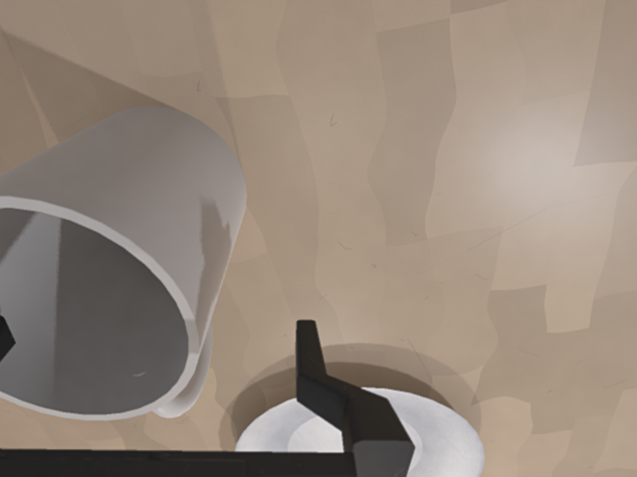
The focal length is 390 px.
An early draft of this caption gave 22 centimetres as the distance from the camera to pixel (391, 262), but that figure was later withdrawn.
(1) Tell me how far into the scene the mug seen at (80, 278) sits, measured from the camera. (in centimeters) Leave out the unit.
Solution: 16.8
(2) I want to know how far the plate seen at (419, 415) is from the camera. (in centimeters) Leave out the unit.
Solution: 26.9
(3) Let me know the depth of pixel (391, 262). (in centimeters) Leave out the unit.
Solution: 21.9
